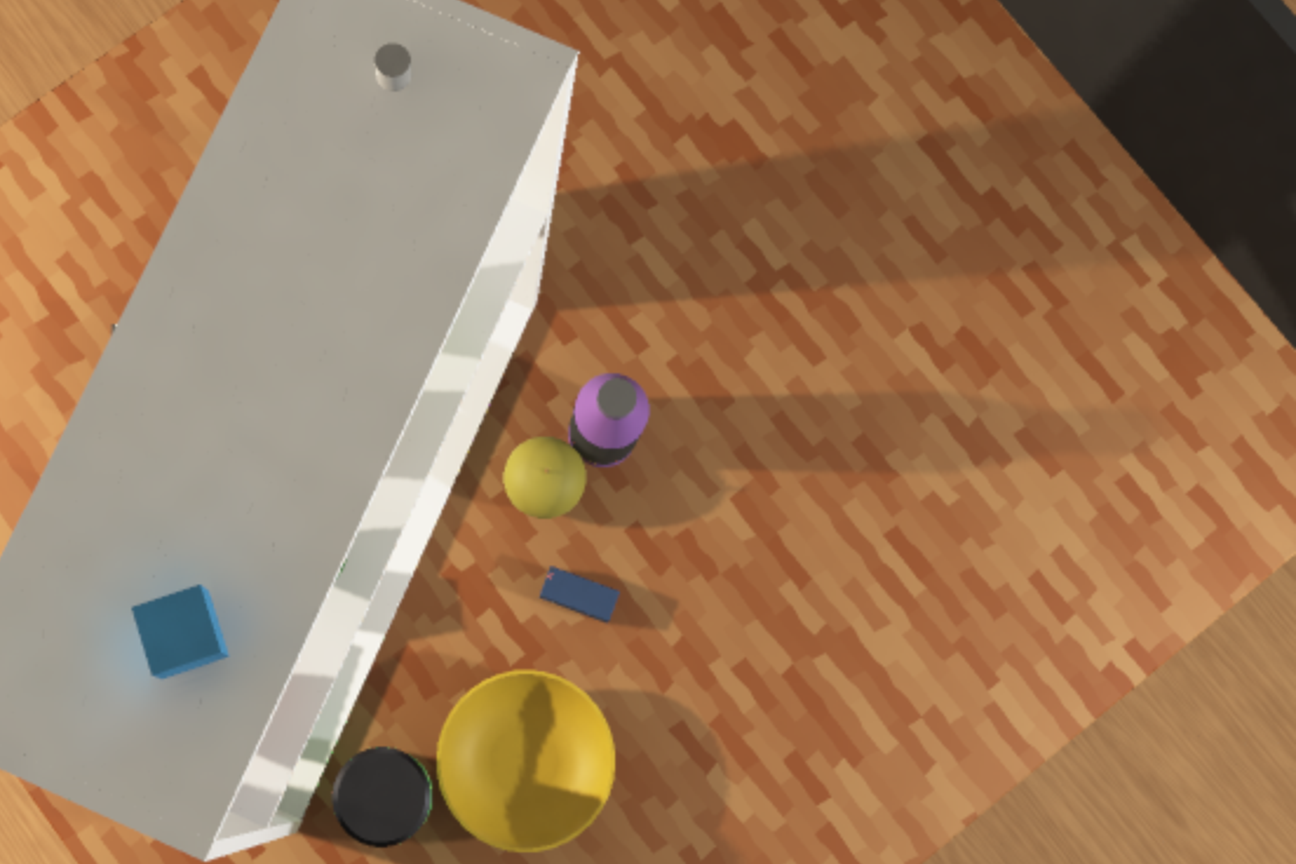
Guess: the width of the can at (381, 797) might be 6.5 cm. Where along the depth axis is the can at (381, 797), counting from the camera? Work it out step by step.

True size: about 7.2 cm
Edge pixels: (334, 797), (430, 797)
Apparent size = 430 - 334 = 96 px
Focal length: about 1970 px
Distance = focal length * true size / apparent size = 1970 * 7.2 / 96 = 147.8 cm
